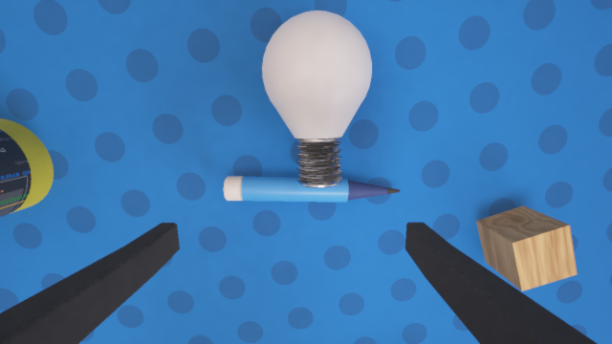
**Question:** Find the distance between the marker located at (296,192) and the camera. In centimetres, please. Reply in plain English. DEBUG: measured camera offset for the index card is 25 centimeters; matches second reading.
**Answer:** The camera is separated from the marker located at (296,192) by 16.9 centimetres.

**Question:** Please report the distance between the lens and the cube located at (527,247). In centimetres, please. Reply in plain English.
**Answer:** The cube located at (527,247) is at a depth of 16 centimetres.

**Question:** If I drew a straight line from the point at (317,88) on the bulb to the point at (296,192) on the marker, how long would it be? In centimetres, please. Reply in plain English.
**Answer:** Taking depth into account, the point at (317,88) on the bulb and the point at (296,192) on the marker are 7.1 centimetres apart.

